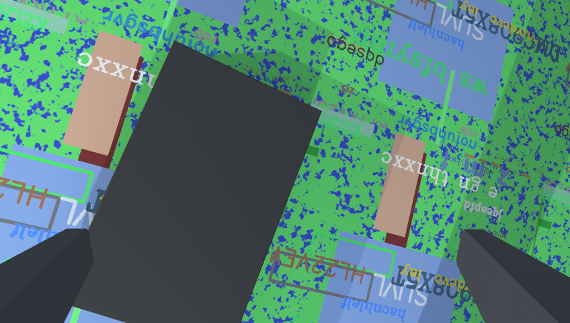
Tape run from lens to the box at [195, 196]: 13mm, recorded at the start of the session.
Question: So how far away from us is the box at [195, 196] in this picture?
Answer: About 284mm, going by the photo. Is 13mm a typo?

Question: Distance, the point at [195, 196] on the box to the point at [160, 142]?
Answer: 42mm

